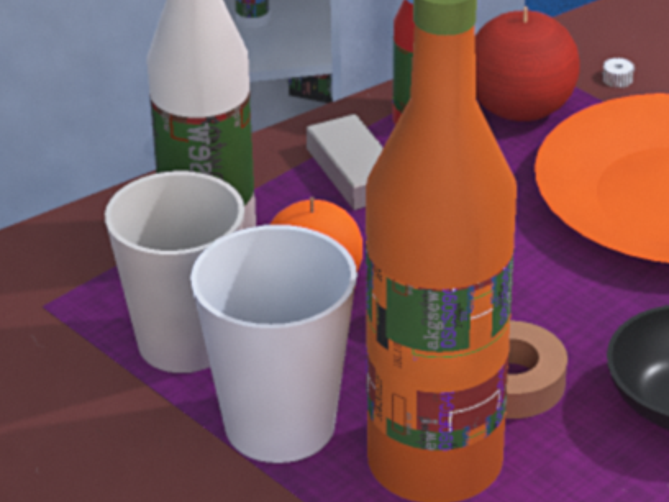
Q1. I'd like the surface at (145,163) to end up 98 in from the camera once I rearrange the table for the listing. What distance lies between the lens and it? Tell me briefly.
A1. It's roughly 97.5 in from the lens.

